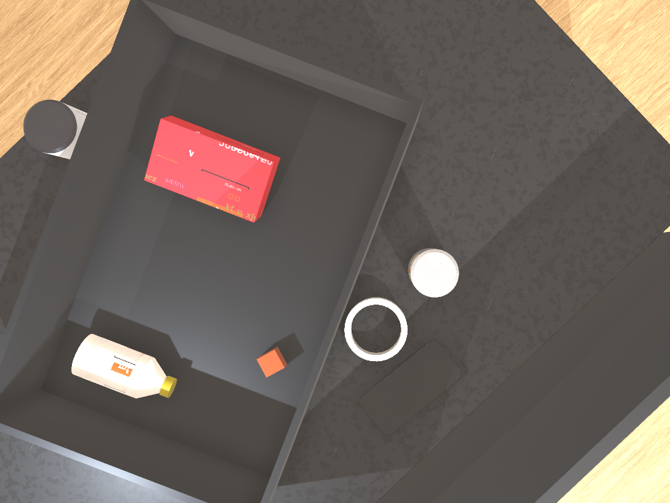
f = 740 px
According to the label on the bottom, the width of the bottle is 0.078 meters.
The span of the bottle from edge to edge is 0.078 meters.
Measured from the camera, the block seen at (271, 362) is 1.385 meters away.
